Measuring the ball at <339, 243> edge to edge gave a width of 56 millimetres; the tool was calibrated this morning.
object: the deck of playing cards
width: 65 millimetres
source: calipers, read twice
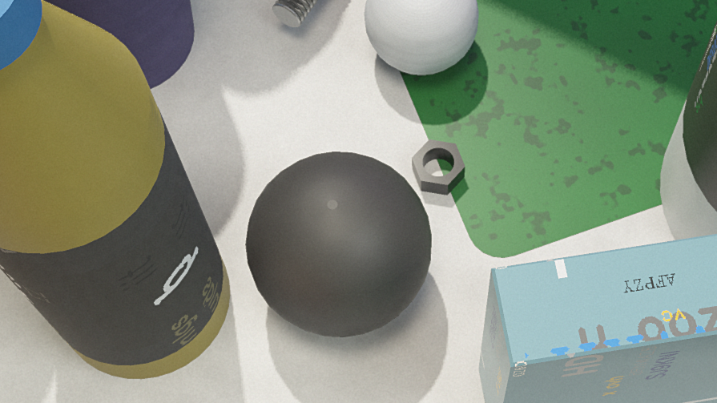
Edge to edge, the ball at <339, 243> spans 56 millimetres.
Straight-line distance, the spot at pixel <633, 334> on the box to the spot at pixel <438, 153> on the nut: 136 millimetres.
